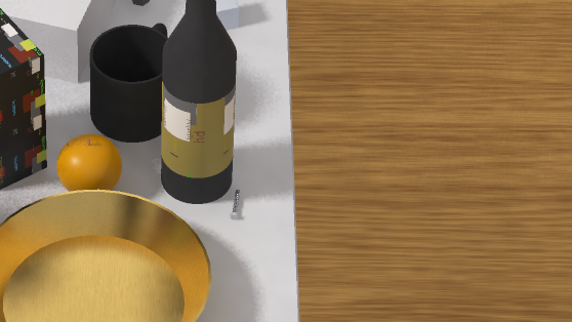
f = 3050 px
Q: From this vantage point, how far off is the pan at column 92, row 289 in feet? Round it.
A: 10
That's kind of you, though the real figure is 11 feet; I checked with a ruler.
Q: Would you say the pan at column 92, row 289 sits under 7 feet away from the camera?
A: Nope.
